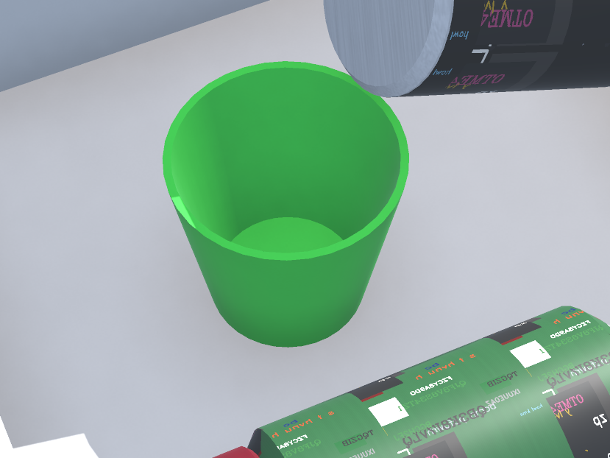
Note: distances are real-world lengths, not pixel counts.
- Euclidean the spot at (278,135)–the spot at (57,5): 11.7 cm
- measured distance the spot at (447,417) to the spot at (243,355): 13 cm
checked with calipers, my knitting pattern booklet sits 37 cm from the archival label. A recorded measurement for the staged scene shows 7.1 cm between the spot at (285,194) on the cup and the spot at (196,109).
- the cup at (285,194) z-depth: 65.4 cm
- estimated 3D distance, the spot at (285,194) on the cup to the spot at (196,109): 7.1 cm
